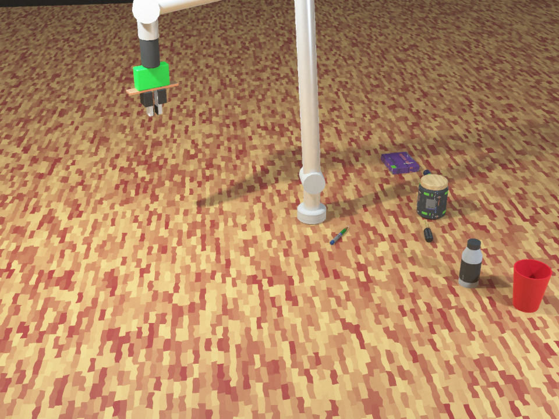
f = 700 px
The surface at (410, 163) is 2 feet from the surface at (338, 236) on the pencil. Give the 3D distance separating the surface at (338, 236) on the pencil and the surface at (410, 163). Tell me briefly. 2 feet, going by the figure you gave.
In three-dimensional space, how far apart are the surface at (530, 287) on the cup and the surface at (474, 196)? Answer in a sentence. I get 2.3 feet.
